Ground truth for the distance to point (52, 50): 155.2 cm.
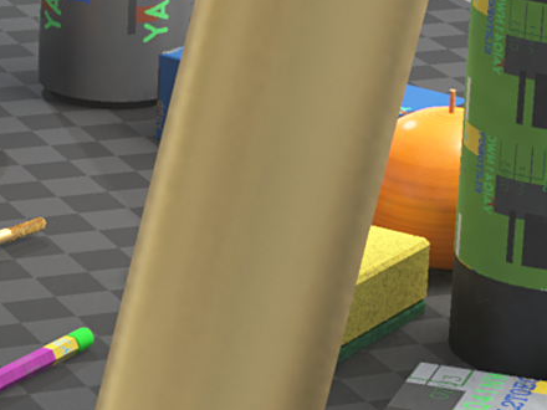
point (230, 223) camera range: 61.3 cm.
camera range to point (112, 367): 63.1 cm.
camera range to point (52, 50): 155.2 cm.
